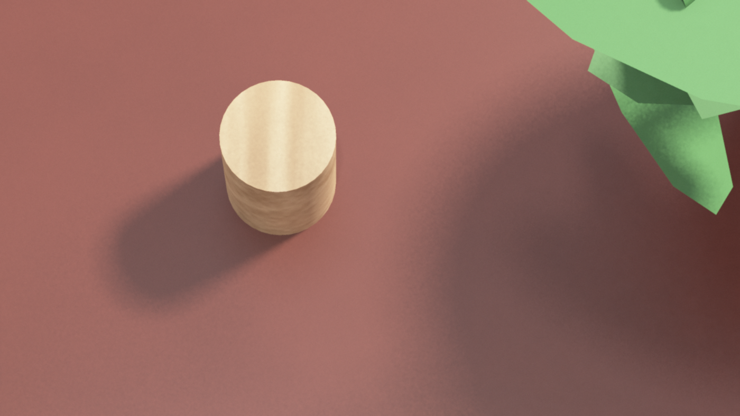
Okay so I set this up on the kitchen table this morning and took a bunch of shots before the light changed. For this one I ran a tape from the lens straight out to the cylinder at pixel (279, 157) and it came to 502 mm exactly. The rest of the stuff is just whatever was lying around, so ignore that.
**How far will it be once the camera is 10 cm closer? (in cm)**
40.2

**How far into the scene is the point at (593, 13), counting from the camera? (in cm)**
24.8

